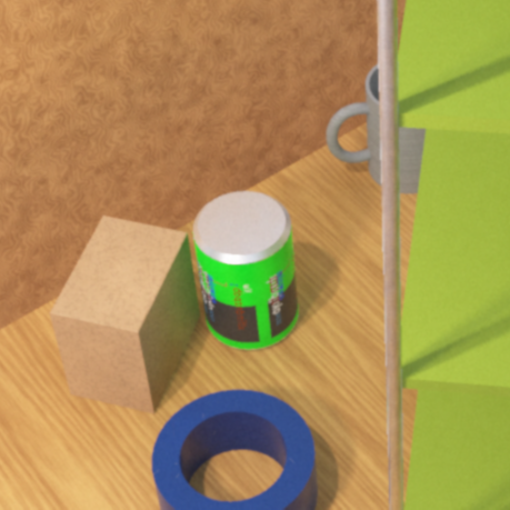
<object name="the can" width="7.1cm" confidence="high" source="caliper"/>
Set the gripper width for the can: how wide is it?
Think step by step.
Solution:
True span = 7.1 cm (your figure)
So the width is 7.1 cm.
